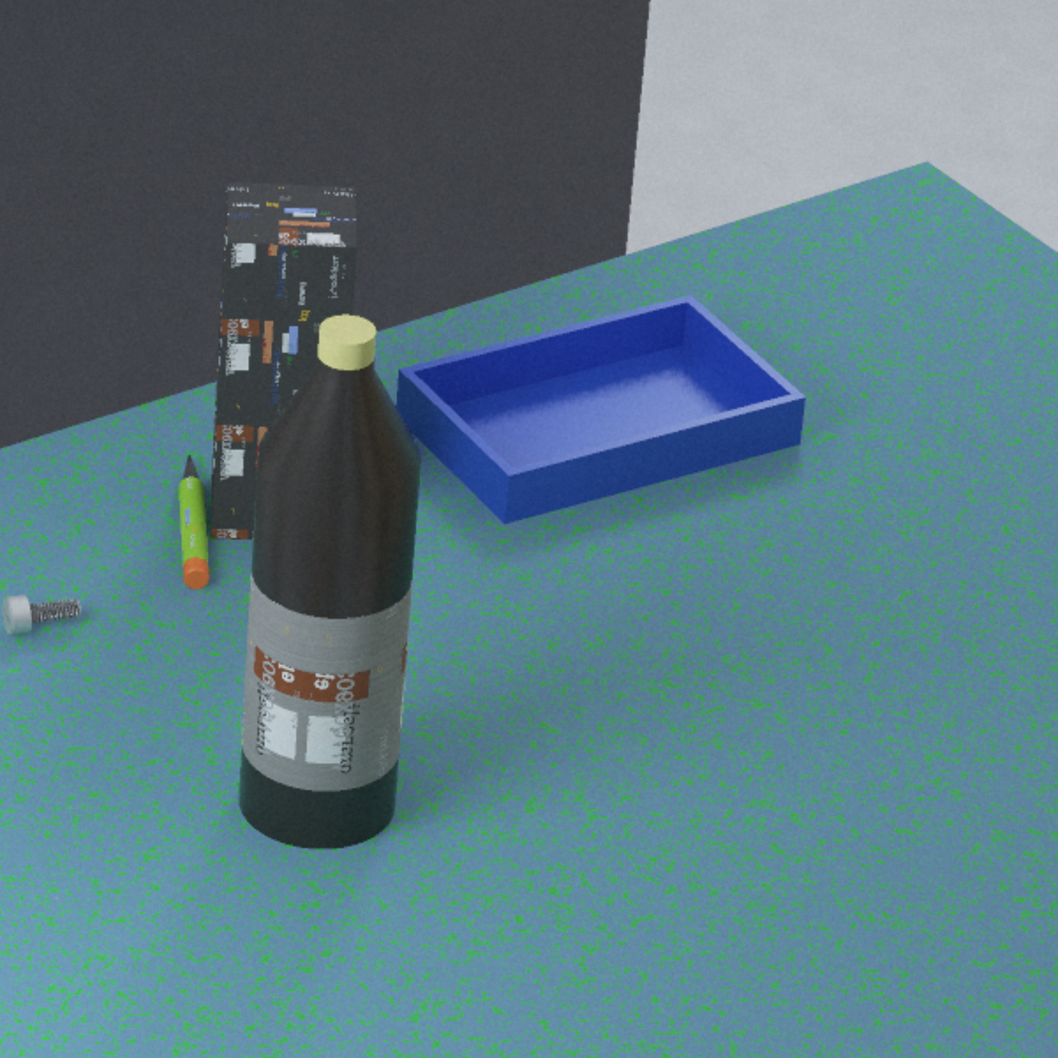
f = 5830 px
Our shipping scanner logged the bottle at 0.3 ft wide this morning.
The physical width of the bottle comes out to 0.3 ft.
